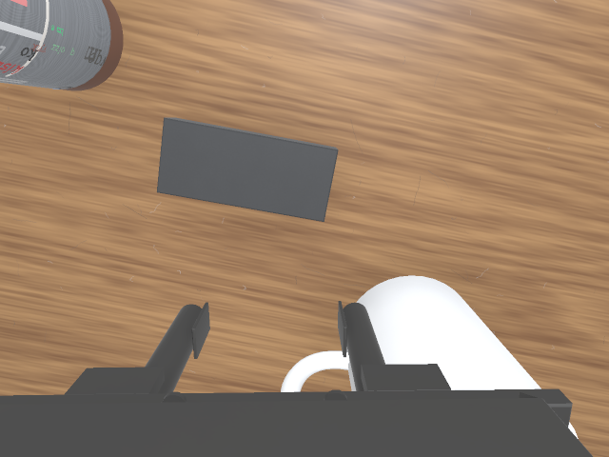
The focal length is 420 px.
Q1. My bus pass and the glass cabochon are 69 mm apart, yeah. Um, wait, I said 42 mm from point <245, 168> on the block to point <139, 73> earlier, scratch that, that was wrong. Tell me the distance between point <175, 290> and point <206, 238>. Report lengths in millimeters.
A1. About 39 mm, straight-line.

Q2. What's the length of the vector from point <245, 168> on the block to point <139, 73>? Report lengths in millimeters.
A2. ~79 mm

